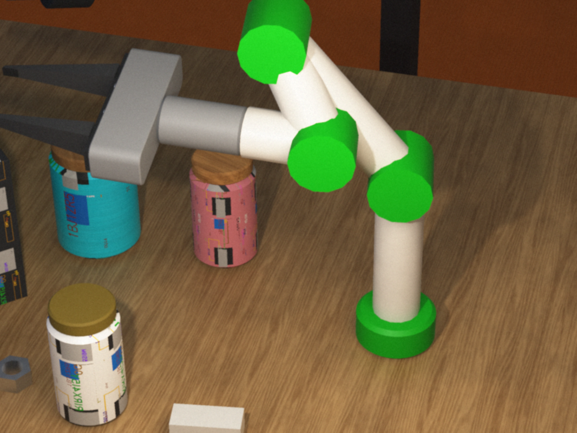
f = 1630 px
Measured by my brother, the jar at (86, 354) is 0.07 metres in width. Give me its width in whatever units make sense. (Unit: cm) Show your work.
True size ≈ 7.0 cm, as given
No estimate is needed, so the answer is 7.0 cm.
